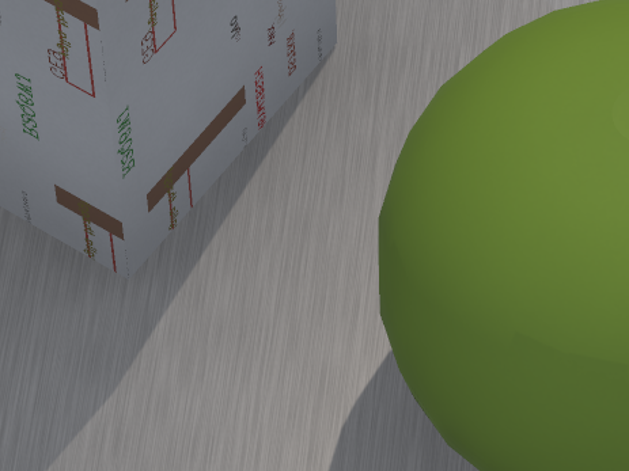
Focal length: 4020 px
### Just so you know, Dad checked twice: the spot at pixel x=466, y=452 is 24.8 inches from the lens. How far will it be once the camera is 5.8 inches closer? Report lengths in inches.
19 inches

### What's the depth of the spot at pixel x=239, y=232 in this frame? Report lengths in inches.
roughly 27.2 inches

